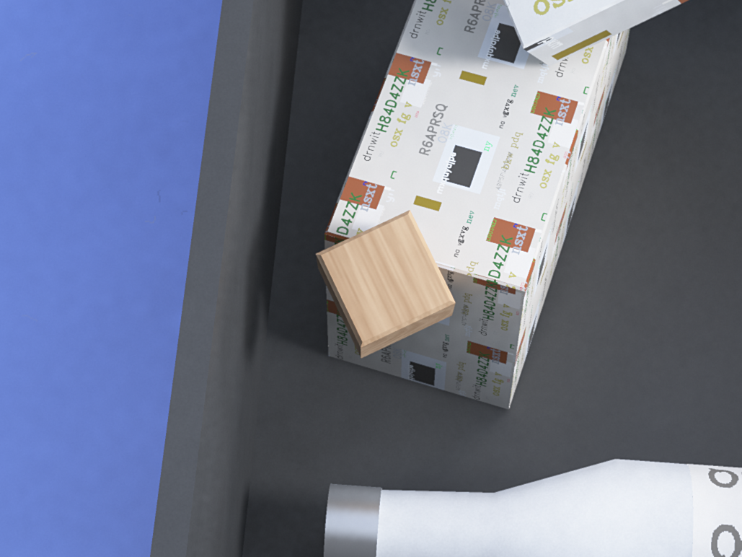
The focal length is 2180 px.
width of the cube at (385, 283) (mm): 33
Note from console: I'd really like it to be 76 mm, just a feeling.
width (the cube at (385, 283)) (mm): 33
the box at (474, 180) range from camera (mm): 710
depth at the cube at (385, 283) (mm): 667
